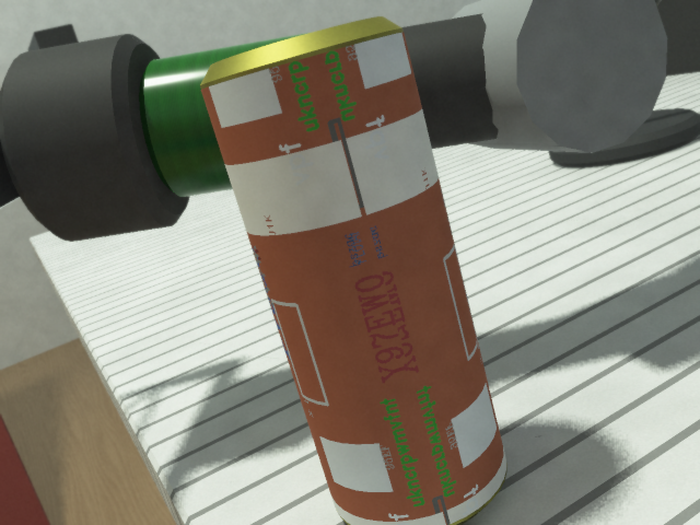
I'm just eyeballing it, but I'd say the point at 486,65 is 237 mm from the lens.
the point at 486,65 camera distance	230 mm
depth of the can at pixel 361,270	167 mm
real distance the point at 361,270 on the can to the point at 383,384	30 mm
